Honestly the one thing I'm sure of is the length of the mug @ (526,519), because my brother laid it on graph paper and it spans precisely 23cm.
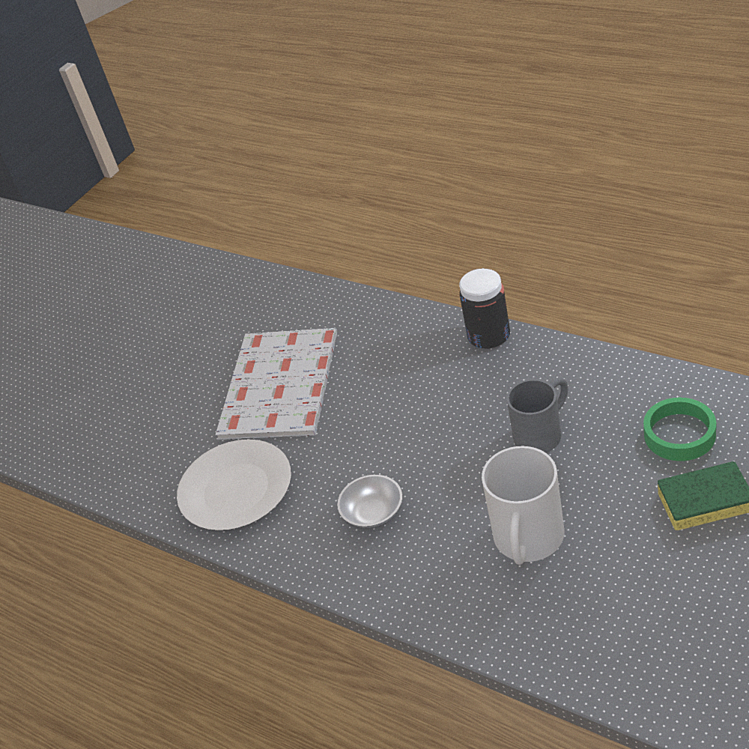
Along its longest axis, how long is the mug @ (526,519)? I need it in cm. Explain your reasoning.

Actual size ≈ 23.0 cm (given)
So the length is 23.0 cm.
